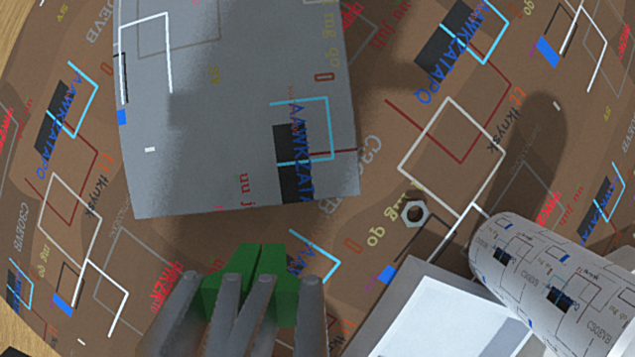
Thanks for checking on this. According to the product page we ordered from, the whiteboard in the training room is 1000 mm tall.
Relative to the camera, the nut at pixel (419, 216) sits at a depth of 183 mm.
